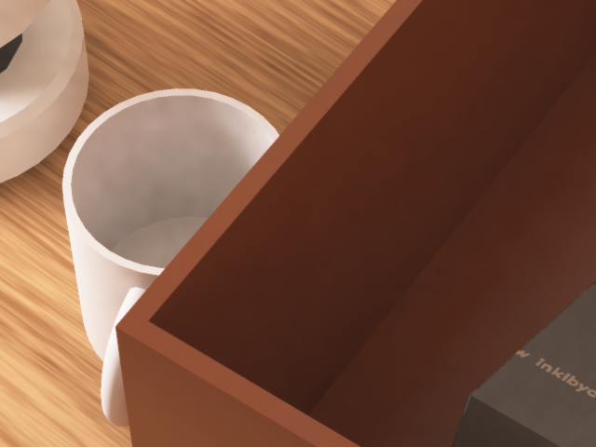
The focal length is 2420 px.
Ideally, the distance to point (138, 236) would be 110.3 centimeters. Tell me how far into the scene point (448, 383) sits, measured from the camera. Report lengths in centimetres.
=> 89 centimeters
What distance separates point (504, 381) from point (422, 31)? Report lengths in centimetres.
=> 11.7 centimeters
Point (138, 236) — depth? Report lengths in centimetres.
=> 92.8 centimeters
